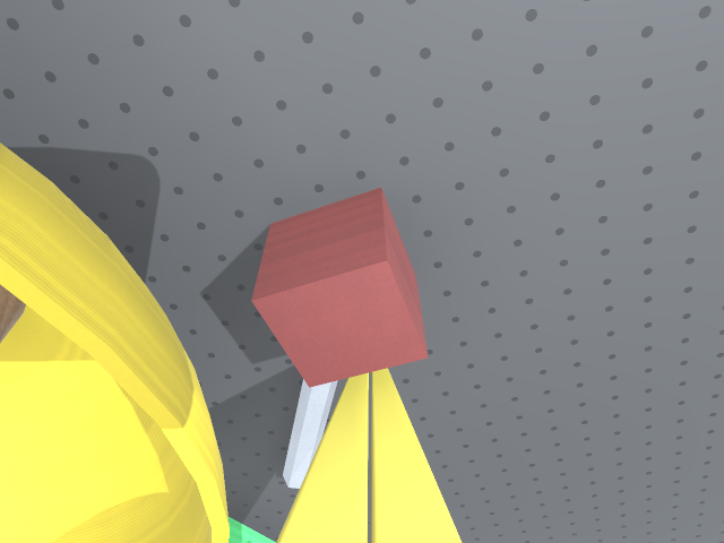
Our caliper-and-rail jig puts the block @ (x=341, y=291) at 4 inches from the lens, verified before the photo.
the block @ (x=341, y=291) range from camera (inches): 4
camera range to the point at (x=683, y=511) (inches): 9
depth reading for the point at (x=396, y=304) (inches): 4
